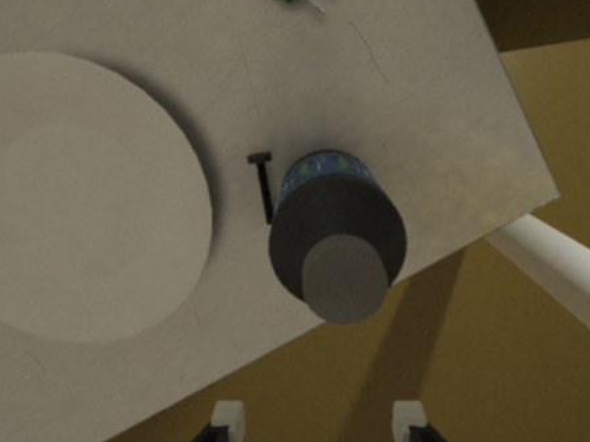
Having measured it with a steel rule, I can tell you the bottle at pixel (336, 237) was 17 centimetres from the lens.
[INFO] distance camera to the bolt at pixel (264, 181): 28.3 centimetres
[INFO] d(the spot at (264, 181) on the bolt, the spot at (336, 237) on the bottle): 12.2 centimetres
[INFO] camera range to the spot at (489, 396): 140.7 centimetres
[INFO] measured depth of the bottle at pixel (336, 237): 17 centimetres
